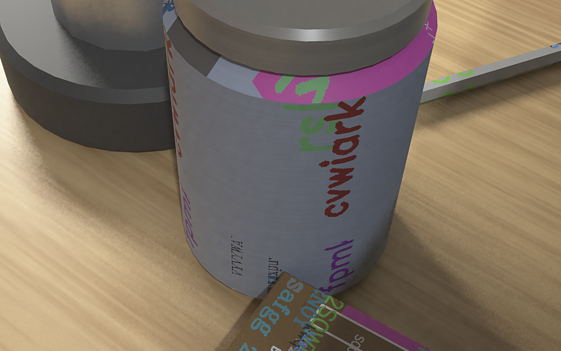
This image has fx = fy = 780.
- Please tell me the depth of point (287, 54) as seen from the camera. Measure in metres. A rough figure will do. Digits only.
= 0.19
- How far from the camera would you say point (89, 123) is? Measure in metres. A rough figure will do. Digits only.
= 0.31
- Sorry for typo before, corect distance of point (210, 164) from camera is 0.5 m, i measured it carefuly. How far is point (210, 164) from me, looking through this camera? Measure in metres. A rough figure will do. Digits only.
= 0.5
